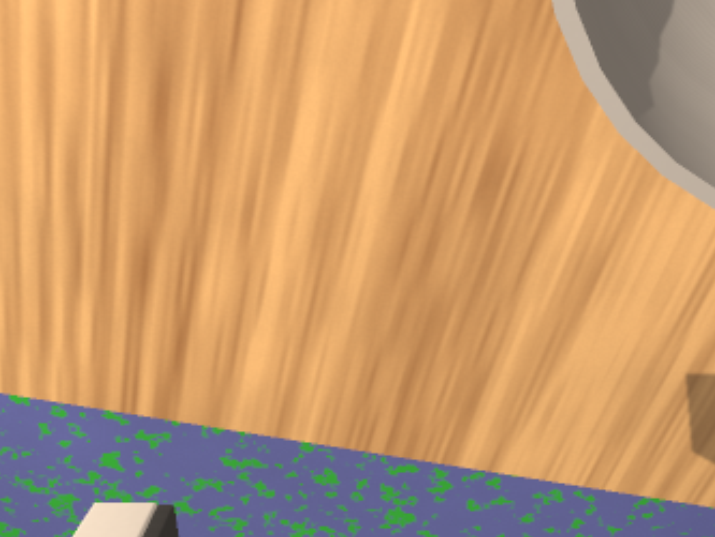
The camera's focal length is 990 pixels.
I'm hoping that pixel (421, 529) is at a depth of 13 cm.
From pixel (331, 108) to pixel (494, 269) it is 5 cm.
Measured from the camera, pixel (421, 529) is 27 cm away.
